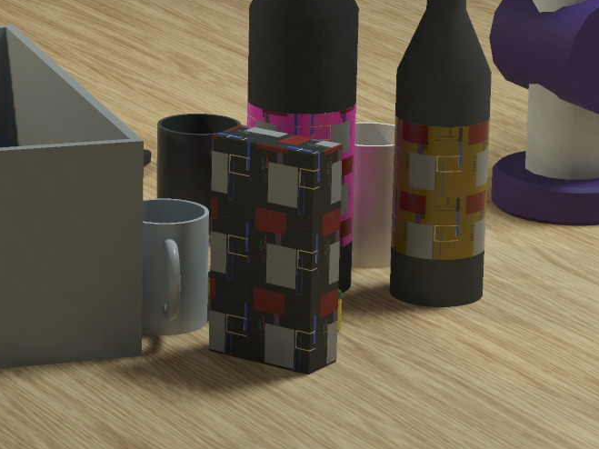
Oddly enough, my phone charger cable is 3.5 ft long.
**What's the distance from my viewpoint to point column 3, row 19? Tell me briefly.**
Point column 3, row 19 is at a depth of 11.3 ft.

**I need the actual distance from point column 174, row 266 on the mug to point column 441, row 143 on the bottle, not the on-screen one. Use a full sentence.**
A string stretched from point column 174, row 266 on the mug to point column 441, row 143 on the bottle would measure 0.8 ft.

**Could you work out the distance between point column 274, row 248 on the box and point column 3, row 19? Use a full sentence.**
The distance from point column 274, row 248 on the box to point column 3, row 19 is 3.9 ft.

